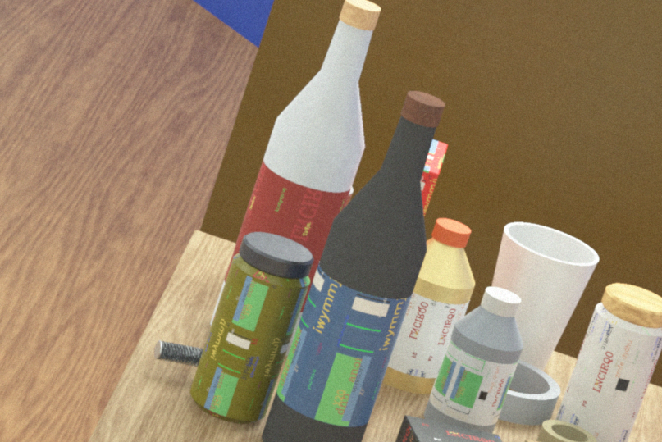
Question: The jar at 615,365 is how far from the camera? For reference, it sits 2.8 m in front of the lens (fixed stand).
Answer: The stated value is 2.8 m.

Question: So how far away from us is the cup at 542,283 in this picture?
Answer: The camera is 2.9 m from the cup at 542,283.

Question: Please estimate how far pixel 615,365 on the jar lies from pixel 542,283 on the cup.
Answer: I get 0.12 m.

